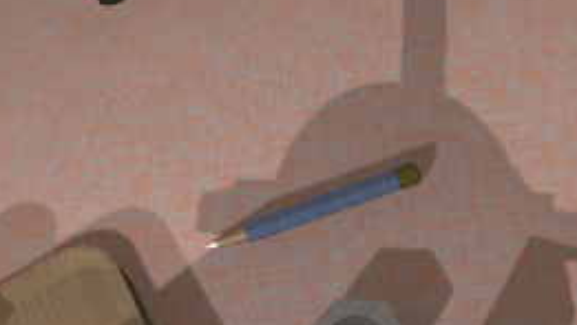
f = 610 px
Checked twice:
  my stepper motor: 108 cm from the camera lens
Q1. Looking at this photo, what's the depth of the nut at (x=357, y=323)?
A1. Around 21.7 cm

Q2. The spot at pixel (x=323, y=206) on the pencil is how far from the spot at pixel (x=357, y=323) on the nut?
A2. Around 5.6 cm

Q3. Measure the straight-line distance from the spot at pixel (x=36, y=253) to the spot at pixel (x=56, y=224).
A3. Around 1.7 cm

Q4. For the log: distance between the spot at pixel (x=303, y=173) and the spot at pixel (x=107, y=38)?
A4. Around 17.5 cm

